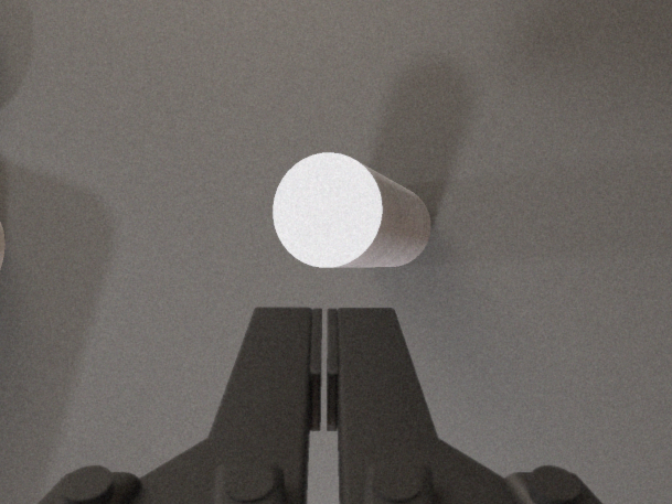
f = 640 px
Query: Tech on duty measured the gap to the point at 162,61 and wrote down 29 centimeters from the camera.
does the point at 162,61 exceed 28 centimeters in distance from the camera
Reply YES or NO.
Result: YES
